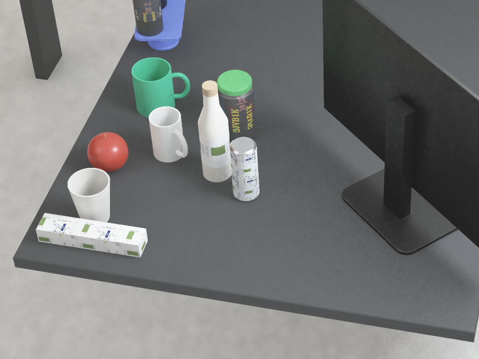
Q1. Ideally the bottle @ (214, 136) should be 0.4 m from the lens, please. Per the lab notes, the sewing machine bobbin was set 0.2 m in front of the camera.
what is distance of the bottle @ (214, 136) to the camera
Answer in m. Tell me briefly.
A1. Along the camera's viewing axis, the bottle @ (214, 136) is 2.6 m out.

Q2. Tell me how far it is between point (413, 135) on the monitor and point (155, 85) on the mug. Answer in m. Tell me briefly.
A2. Point (413, 135) on the monitor and point (155, 85) on the mug are 0.6 m apart.

